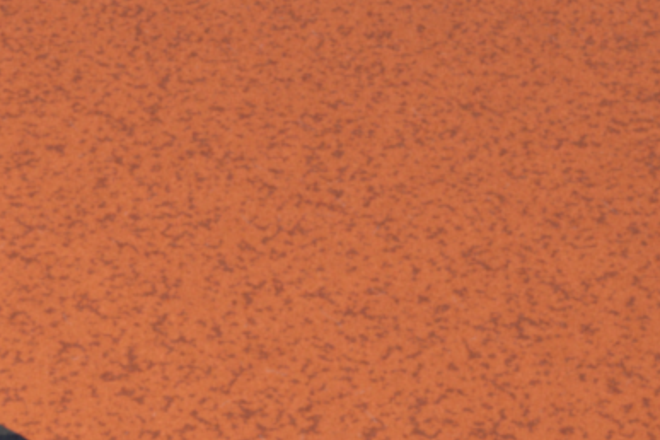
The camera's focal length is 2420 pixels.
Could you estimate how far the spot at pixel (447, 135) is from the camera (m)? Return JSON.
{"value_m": 2.77}
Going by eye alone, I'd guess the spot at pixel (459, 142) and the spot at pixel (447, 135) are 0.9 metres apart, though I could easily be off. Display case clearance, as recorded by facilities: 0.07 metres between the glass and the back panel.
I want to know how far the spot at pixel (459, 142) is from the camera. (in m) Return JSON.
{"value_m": 2.75}
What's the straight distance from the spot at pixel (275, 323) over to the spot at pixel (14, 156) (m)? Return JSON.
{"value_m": 0.45}
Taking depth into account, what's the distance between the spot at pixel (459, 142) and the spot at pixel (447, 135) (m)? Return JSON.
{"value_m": 0.02}
